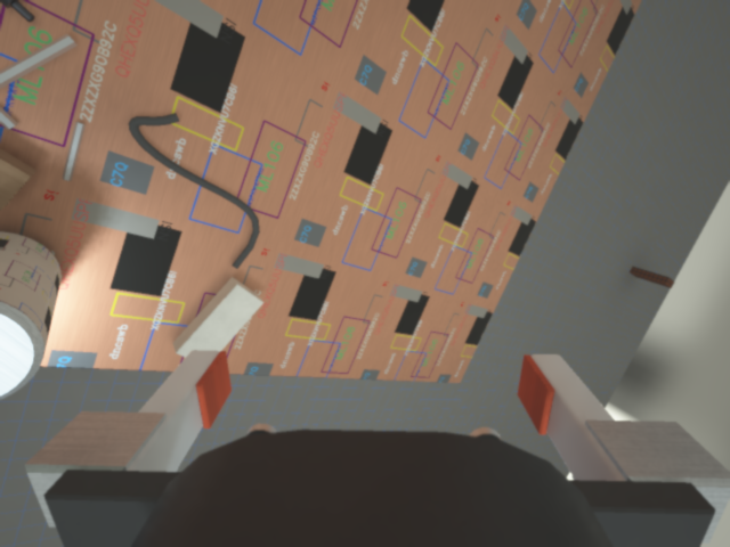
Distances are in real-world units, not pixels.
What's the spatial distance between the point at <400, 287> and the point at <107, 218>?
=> roughly 33.7 centimeters
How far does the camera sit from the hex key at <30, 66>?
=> Close to 24.3 centimeters.
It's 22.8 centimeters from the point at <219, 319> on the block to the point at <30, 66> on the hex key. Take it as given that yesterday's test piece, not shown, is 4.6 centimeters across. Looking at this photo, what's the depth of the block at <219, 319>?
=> The camera is 36 centimeters from the block at <219, 319>.
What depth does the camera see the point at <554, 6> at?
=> 48.3 centimeters from the camera.
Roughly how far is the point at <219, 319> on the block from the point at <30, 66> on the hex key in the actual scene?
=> Using the given value, 22.8 centimeters.
